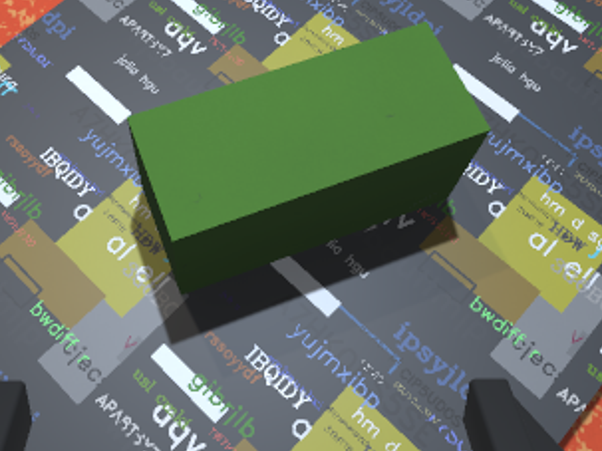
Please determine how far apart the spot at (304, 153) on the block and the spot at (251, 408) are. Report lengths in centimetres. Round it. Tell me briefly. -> About 6 cm apart.
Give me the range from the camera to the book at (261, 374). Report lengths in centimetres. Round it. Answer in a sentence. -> I'd say 18 cm.
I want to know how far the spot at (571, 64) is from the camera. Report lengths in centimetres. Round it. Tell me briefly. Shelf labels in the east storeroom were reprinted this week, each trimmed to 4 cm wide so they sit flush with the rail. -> Estimated at 21 cm.
